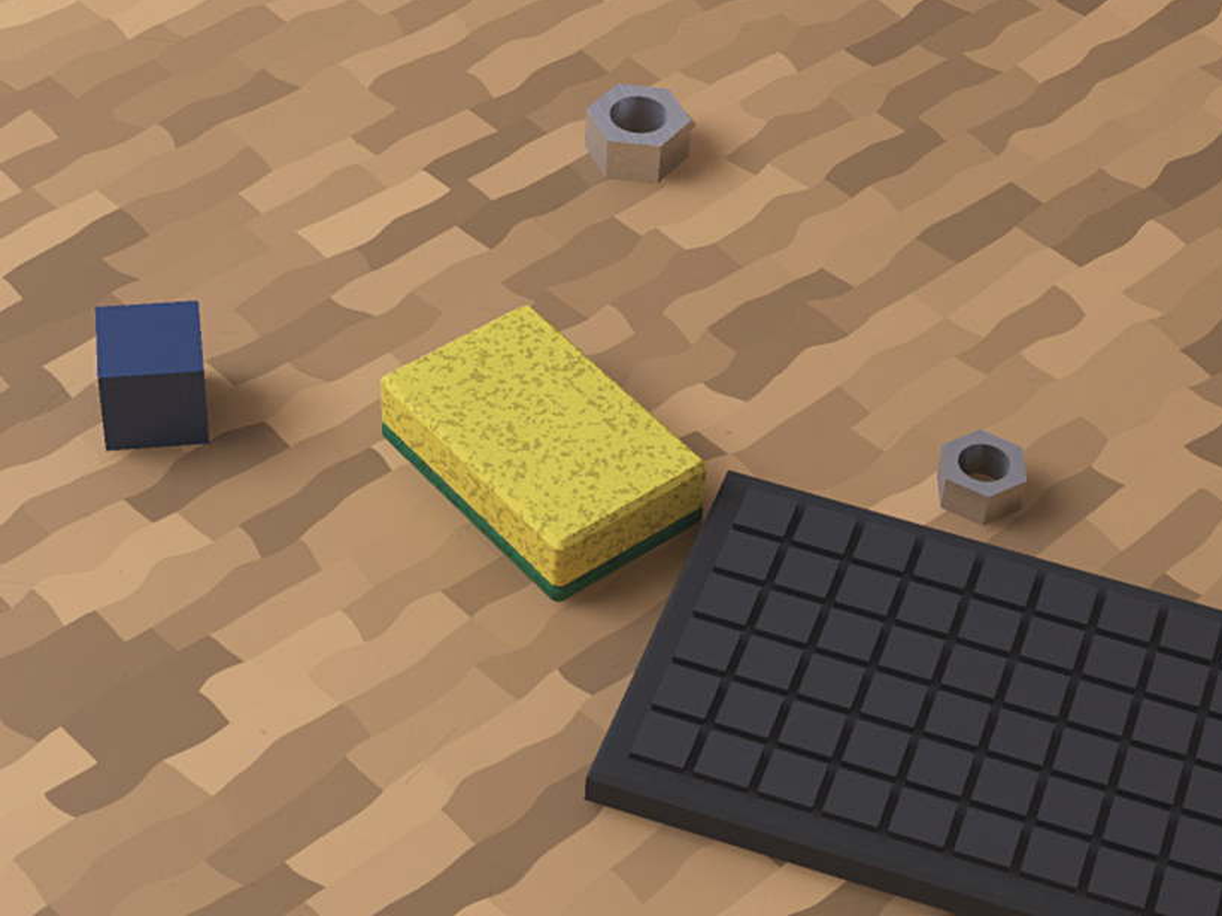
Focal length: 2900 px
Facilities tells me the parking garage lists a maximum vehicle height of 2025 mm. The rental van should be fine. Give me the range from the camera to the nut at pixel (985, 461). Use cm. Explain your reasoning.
Physical size ≈ 2.8 cm
Edges: (937, 478), (1025, 478)
Size in pixels = 1025 - 937 = 88 px
Depth = focal length · physical size / size in pixels = 2900 · 2.8 / 88 = 92.3 cm
